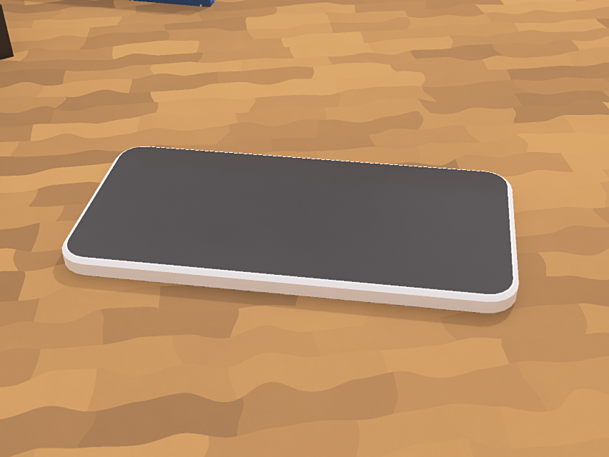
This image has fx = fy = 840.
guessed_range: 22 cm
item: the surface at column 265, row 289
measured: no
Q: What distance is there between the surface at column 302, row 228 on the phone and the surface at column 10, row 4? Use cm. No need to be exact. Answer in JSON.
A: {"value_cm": 29}
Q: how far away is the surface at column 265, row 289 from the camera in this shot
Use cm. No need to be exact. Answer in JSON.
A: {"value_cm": 29}
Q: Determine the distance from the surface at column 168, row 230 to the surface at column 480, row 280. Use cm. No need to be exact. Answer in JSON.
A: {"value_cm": 11}
